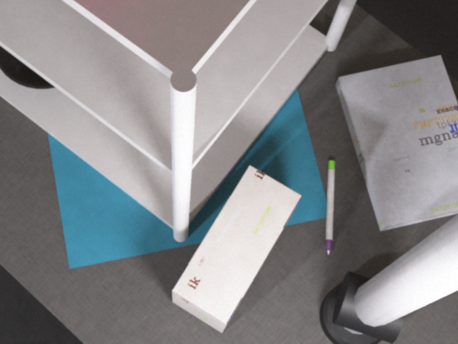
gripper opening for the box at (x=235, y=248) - 6.6 cm
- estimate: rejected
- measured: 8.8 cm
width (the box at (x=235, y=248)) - 8.8 cm
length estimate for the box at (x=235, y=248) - 23 cm
